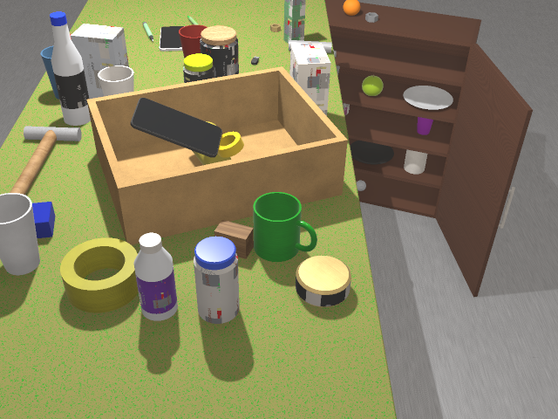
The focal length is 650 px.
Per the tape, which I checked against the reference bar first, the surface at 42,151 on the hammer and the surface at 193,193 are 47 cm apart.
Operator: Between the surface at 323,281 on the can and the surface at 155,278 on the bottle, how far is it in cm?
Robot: 31.1 centimeters
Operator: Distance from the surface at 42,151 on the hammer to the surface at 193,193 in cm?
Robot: 47 centimeters
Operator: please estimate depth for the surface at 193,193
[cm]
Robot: 133.4 centimeters
